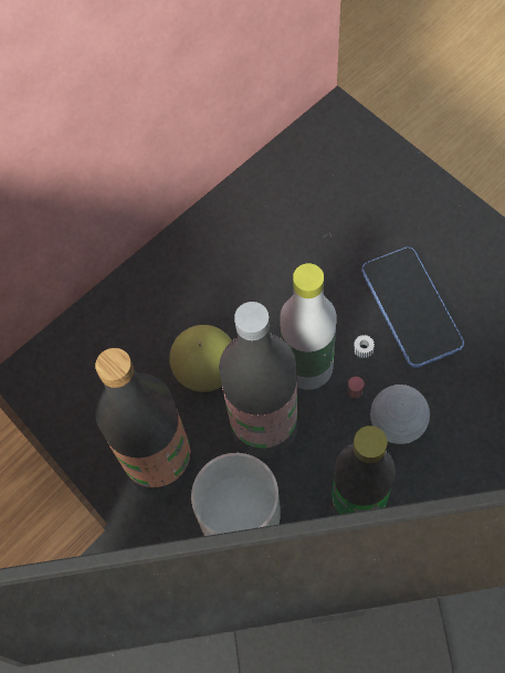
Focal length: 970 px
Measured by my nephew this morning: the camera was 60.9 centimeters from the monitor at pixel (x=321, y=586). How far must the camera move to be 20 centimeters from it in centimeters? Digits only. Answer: 40.9
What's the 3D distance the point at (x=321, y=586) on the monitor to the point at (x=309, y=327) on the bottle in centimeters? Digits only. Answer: 25.9
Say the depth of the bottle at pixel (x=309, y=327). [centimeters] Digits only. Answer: 81
